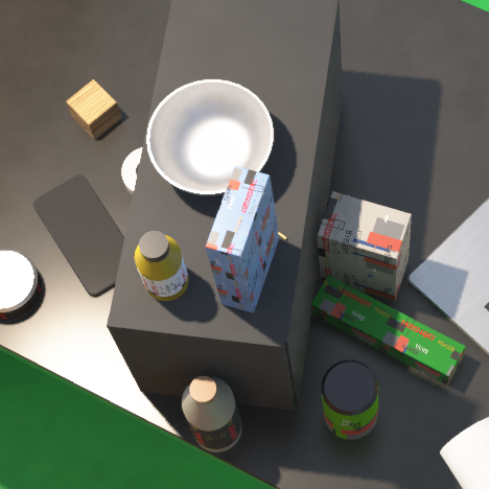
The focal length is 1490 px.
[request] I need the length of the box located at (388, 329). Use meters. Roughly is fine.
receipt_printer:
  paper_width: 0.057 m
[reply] 0.2
